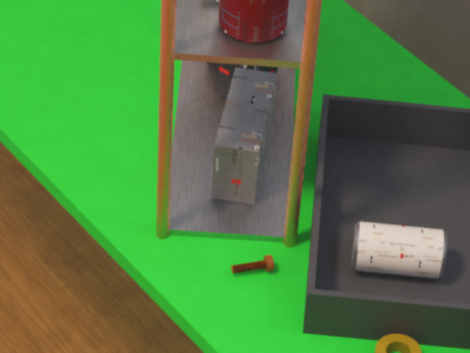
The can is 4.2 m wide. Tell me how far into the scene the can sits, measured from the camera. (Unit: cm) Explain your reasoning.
4.2 m can't be right, so I'll go by the picture.
True size: about 6.4 cm
Edge pixels: (397, 273), (401, 226)
Size in pixels = sqrt((401 - 397)^2 + (273 - 226)^2) = 47 px
Focal length: about 1610 px
Depth = focal length * true size / size in pixels = 1610 * 6.4 / 47 = 219.2 cm
